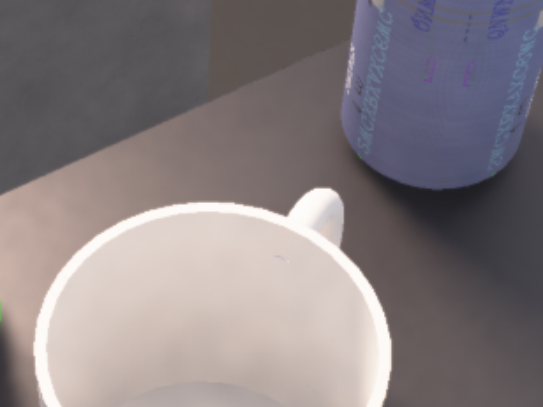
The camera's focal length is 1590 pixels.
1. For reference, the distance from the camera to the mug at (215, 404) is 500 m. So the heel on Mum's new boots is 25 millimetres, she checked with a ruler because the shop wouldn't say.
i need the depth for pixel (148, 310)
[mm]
464 millimetres
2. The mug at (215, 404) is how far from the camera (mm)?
Roughly 499 millimetres. The 500 m figure must have the wrong number or unit.
